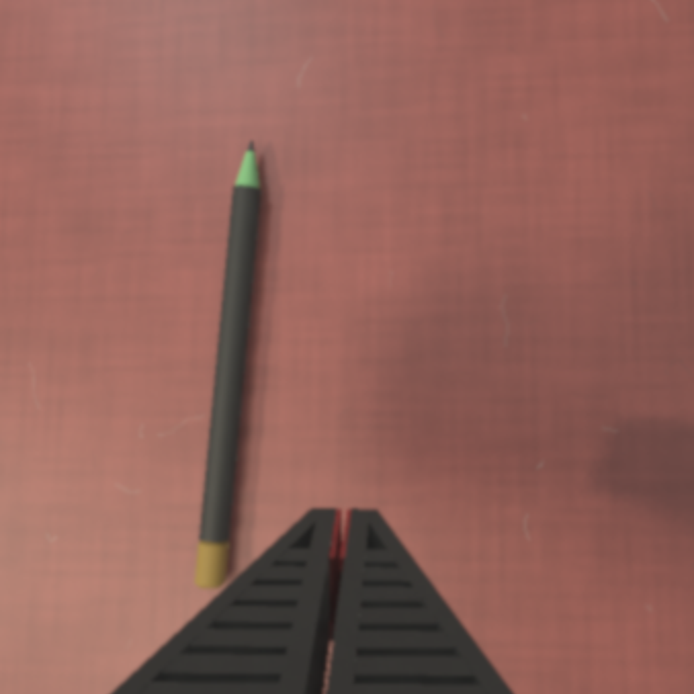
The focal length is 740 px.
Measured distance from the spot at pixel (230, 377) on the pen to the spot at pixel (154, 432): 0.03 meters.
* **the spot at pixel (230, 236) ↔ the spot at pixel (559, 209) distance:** 0.09 meters
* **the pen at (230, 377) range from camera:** 0.21 meters
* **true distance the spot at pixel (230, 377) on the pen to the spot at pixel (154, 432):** 0.03 meters
